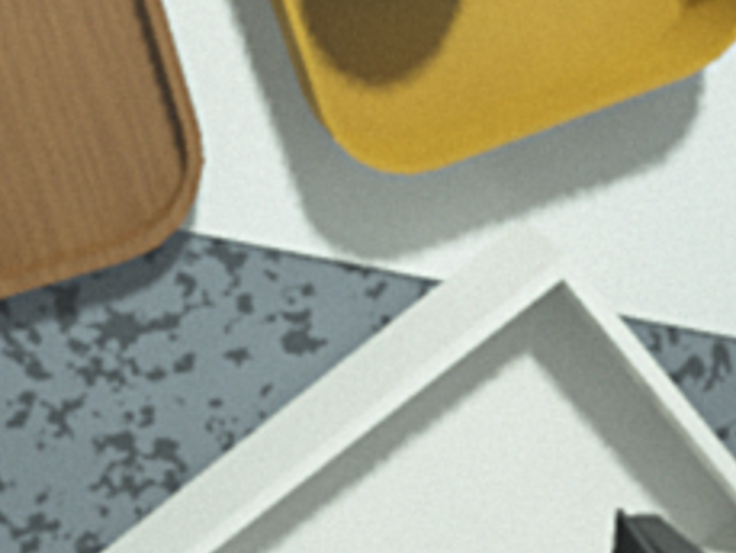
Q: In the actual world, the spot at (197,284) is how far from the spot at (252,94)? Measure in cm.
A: 6.9 cm
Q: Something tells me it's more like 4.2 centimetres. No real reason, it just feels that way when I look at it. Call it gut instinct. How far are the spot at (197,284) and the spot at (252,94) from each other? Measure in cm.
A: 6.9 cm
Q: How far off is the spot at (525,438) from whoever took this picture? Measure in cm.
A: 44.9 cm
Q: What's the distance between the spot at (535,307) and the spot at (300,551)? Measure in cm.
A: 12.3 cm
